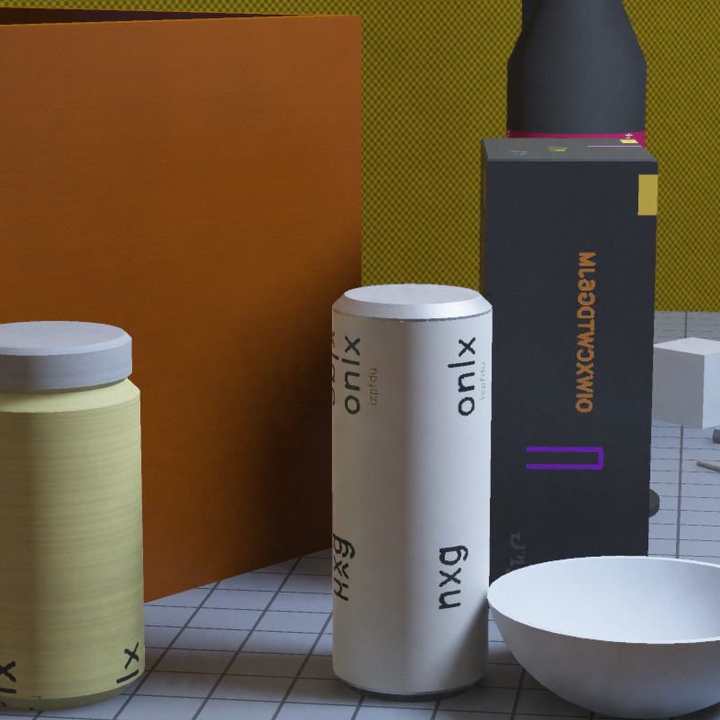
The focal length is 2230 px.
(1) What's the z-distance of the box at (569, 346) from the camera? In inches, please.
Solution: 32.5
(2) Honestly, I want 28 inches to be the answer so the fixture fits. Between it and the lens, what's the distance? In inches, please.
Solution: 32.5
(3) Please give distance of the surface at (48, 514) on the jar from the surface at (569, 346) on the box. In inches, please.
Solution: 8.5
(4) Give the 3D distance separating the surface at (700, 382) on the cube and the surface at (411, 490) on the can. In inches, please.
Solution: 18.5
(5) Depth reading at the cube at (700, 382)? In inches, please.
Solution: 45.8
